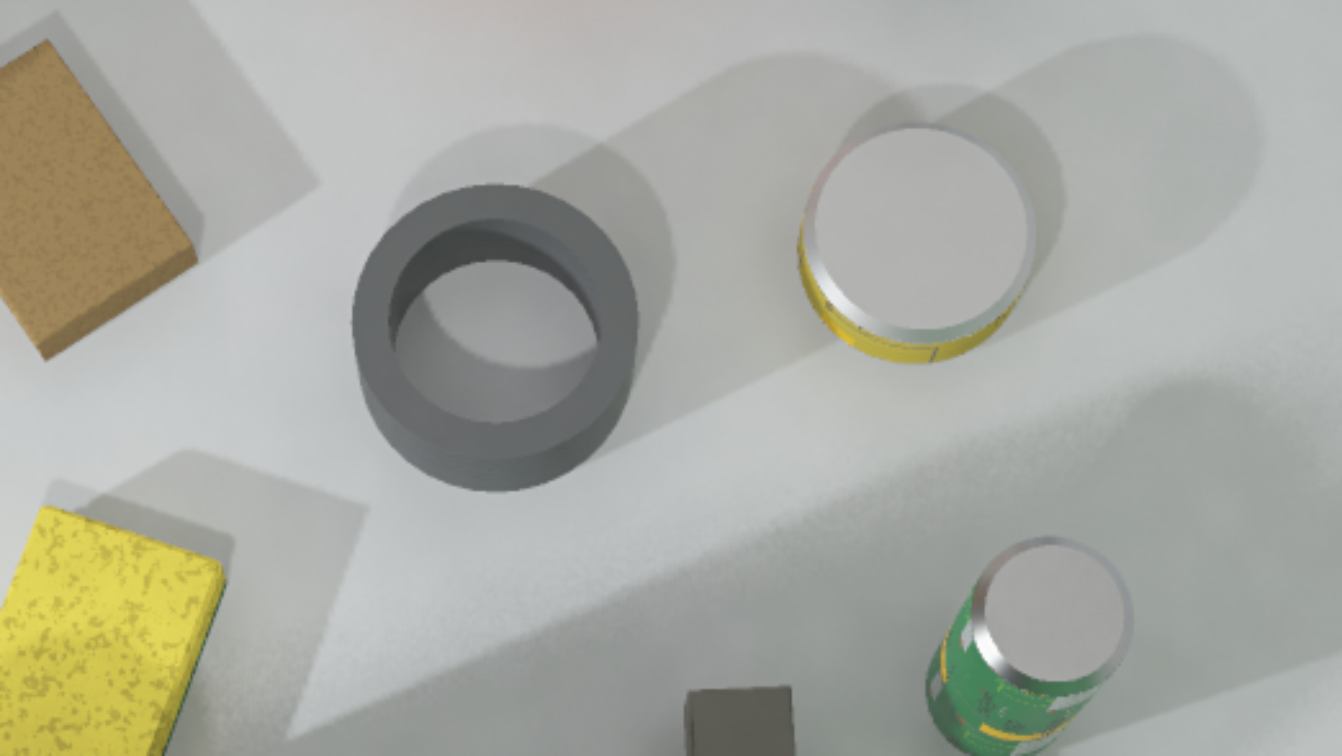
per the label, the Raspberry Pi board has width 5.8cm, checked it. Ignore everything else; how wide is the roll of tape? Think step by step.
Distance from the camera ≈ 119.0 cm
Opposite edges: (353, 325), (635, 350)
Apparent size = √((635 - 353)² + (350 - 325)²) = 283 px
Focal length ≈ 3350 px
Actual size = distance from the camera × apparent size / focal length = 119.0 × 283 / 3350 = 10.1 cm
